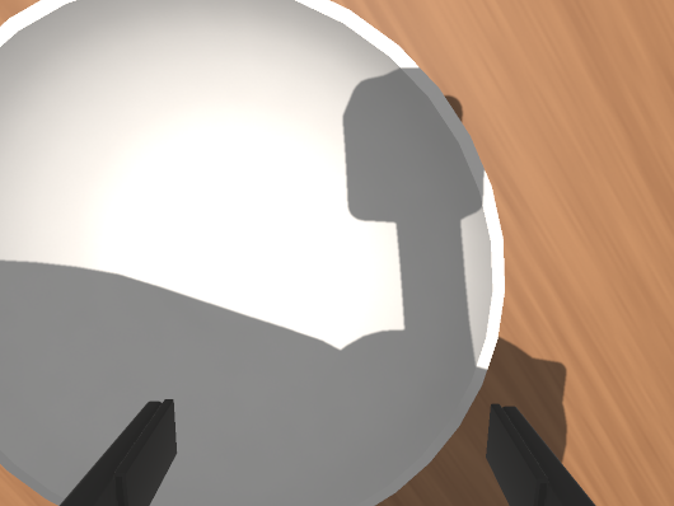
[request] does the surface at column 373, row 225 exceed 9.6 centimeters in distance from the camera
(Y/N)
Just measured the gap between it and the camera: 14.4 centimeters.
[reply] Y
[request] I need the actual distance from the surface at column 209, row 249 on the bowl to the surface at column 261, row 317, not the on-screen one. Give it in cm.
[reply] 2.9
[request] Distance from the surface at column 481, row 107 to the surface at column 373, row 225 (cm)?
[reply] 5.1
